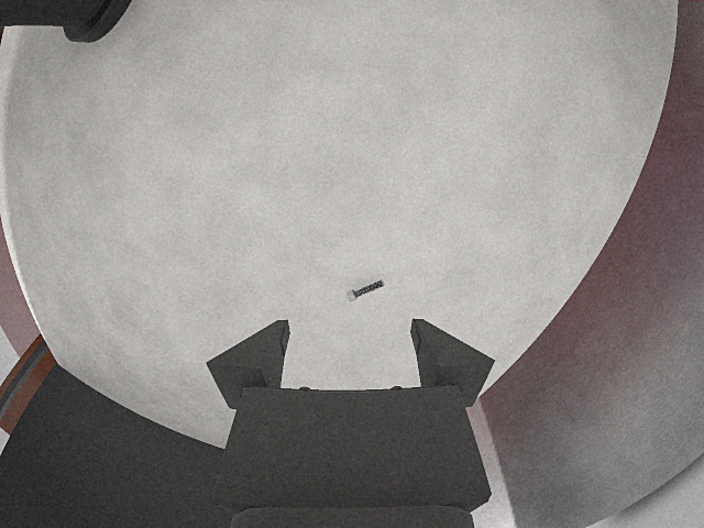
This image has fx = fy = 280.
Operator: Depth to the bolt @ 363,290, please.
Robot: Looks like 22.5 centimeters.
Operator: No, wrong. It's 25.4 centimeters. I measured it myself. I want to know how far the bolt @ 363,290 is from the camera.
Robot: From what you told me, 25.4 centimeters.
